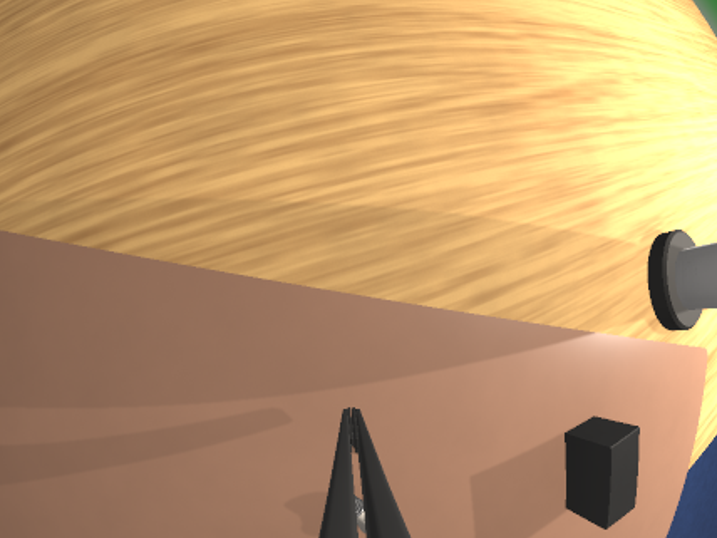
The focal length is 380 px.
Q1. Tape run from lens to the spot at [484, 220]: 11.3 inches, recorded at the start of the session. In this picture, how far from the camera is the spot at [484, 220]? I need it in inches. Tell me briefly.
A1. The camera depth at the spot at [484, 220] is 11.3 inches.

